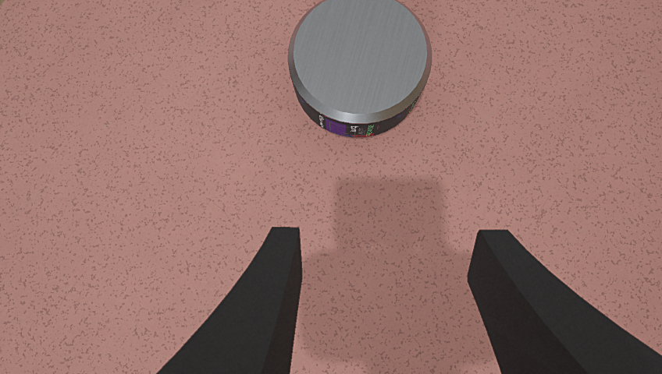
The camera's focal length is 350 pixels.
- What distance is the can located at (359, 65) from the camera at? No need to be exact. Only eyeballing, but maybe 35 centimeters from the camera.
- around 20 centimeters
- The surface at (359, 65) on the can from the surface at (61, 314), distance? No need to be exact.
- around 24 centimeters
